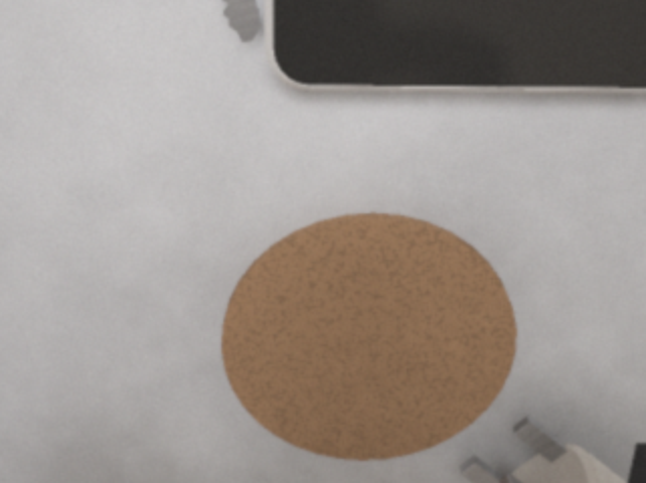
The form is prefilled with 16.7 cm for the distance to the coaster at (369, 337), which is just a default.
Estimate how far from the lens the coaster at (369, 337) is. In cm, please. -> 22.8 cm.
